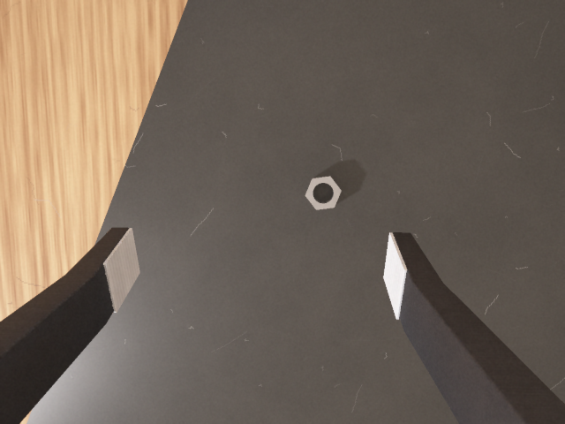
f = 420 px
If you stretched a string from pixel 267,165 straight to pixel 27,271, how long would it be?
The segment joining pixel 267,165 and pixel 27,271 has a length of 6 in.
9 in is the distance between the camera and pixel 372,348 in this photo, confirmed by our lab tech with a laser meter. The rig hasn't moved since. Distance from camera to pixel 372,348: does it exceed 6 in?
Yes
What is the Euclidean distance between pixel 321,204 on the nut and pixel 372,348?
The distance from pixel 321,204 on the nut to pixel 372,348 is 3 in.
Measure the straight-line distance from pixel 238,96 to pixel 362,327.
Between pixel 238,96 and pixel 362,327, the distance is 5 in.
